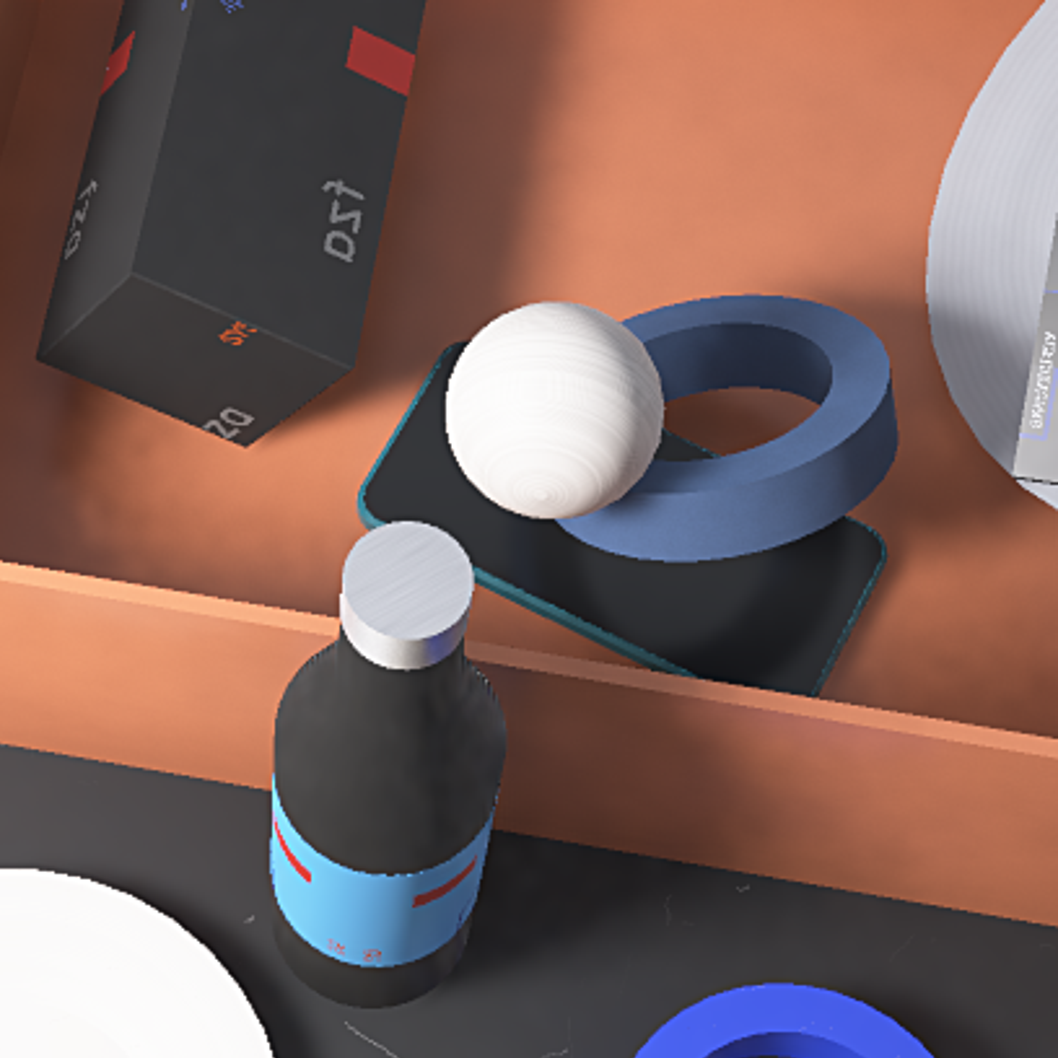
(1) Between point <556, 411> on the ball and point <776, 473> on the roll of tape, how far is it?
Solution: 3 inches
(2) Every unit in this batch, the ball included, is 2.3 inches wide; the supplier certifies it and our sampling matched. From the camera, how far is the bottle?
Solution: 28.1 inches
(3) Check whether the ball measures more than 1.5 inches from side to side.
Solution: yes
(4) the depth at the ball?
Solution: 31.4 inches
